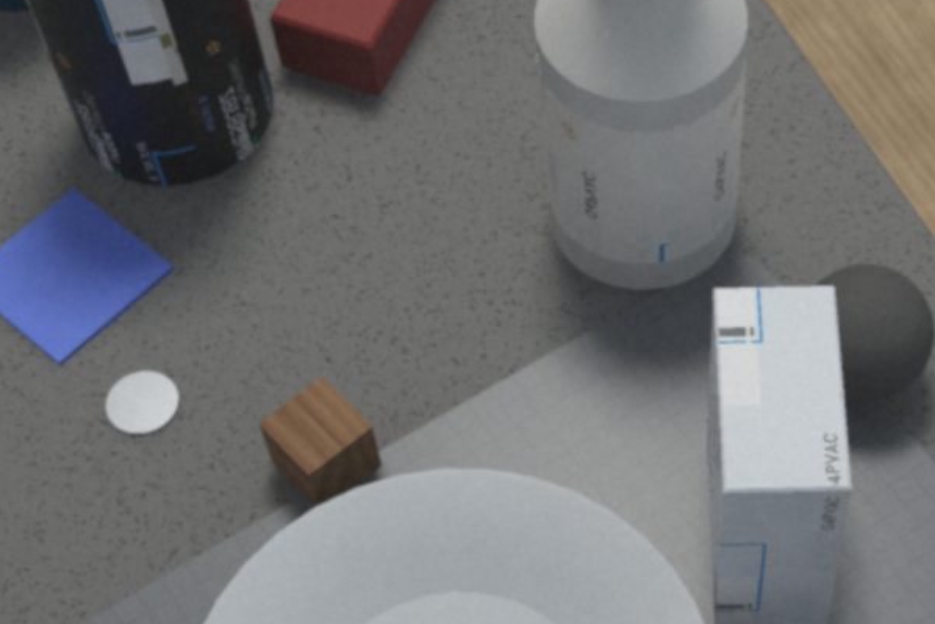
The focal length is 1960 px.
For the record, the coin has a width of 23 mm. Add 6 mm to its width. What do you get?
29 mm

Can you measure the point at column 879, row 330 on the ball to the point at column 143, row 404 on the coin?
roughly 236 mm

